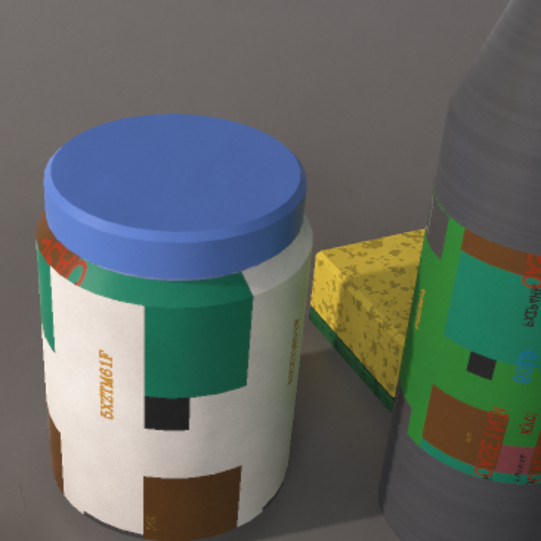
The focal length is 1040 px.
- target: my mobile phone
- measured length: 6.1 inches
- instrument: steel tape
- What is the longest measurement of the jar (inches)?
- 5.1 inches
